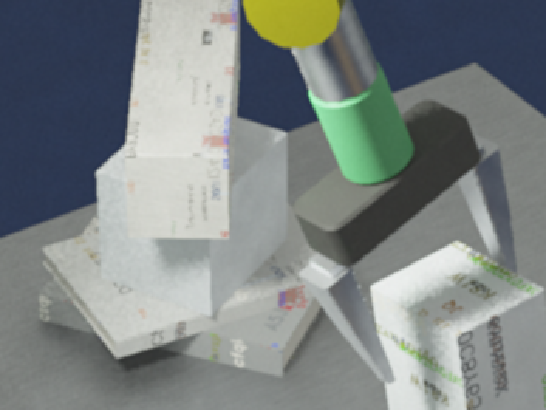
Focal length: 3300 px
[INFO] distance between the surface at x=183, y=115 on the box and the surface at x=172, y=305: 0.16 meters
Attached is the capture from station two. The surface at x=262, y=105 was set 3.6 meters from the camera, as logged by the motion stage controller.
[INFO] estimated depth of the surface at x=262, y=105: 3.6 meters
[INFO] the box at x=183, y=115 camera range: 2.08 meters
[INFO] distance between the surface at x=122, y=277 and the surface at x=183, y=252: 0.06 meters
